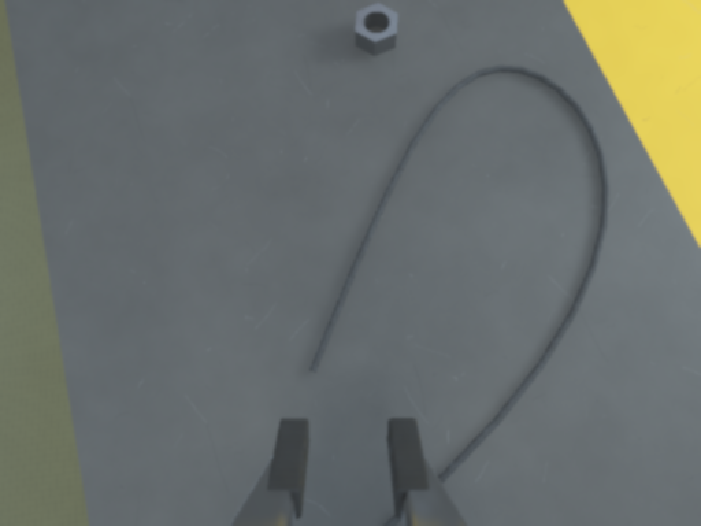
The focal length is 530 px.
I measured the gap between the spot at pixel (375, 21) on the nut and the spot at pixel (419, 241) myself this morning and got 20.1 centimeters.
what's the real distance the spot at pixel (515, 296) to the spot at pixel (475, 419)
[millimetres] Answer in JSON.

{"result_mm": 94}

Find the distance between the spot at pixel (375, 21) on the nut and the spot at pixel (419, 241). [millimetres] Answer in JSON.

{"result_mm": 201}

